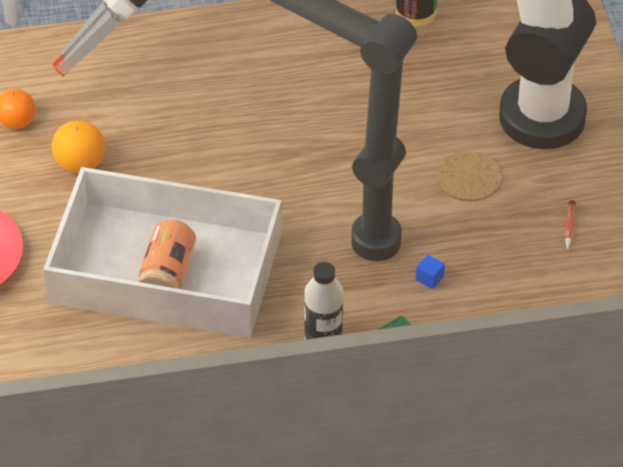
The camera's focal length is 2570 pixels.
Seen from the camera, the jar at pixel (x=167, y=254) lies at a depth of 367 centimeters.
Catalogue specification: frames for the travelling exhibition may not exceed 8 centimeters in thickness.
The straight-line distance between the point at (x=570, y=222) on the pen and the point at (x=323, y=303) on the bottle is 45 centimeters.
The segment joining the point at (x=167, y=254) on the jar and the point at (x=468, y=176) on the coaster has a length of 49 centimeters.
